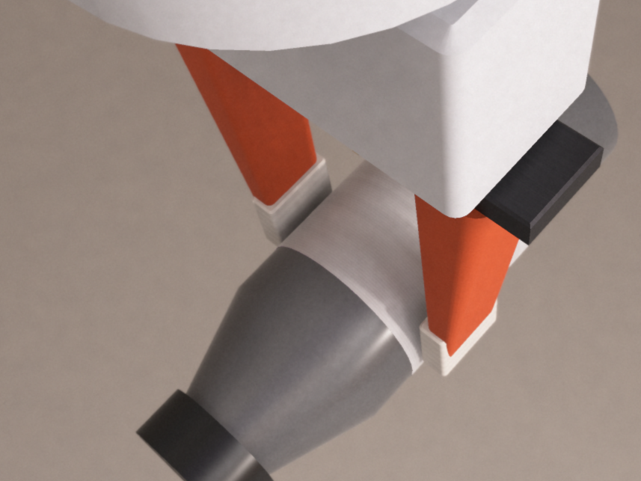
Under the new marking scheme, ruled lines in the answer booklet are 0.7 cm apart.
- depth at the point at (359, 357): 22 cm
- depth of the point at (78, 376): 69 cm
